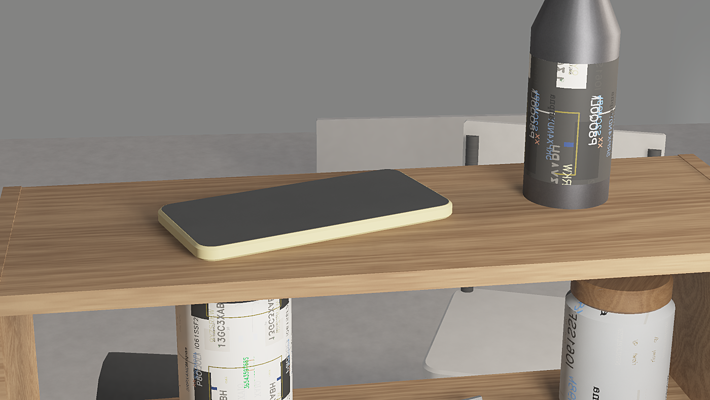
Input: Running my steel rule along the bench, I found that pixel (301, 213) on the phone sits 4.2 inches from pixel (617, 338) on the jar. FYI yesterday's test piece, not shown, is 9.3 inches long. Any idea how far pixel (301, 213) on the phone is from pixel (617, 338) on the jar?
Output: 4.2 inches
